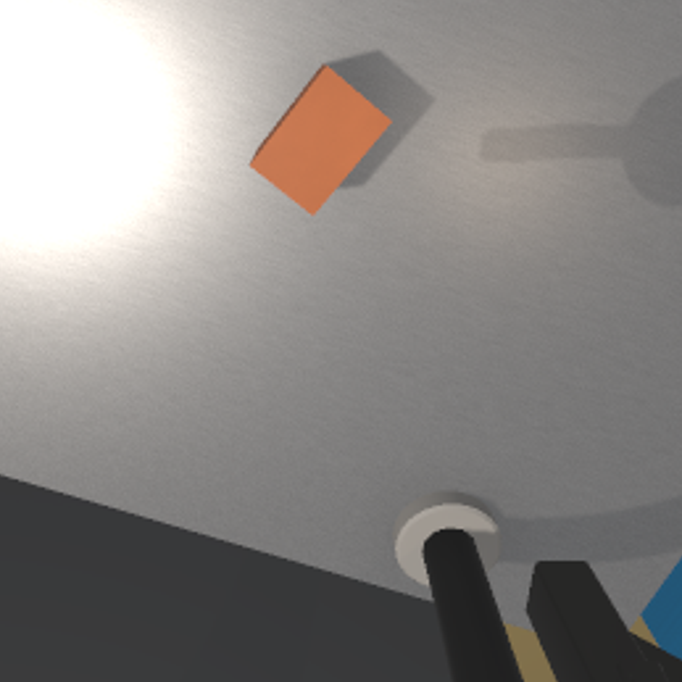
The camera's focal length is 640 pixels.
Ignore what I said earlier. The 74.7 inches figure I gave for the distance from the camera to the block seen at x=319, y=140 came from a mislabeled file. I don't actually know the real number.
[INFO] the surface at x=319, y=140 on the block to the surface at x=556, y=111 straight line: 7 inches
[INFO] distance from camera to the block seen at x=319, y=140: 14.4 inches
